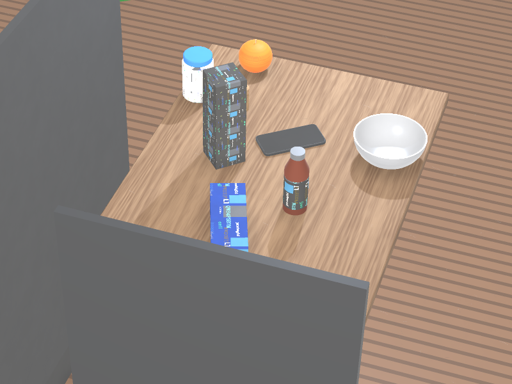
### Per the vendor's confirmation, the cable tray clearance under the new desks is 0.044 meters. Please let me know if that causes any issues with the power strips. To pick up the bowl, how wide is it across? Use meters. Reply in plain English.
I'd say 0.16 m.

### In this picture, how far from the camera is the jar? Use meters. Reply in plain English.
Close to 2.79 m.

